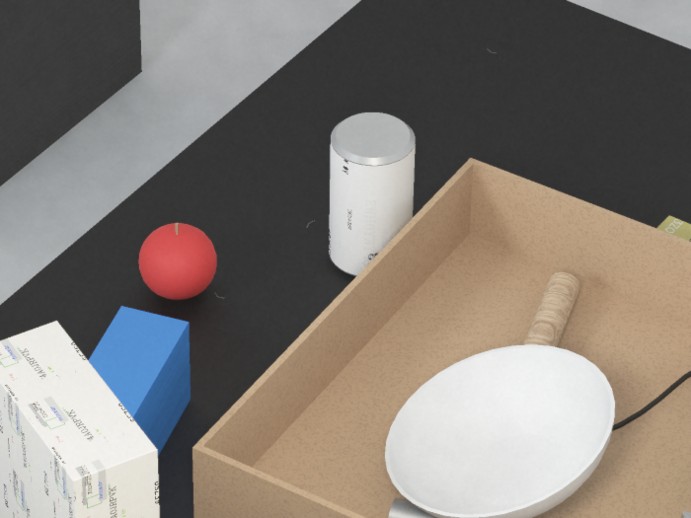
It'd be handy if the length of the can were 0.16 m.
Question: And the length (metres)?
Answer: Roughly 0.12 m

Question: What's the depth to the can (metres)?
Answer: Roughly 2.6 m

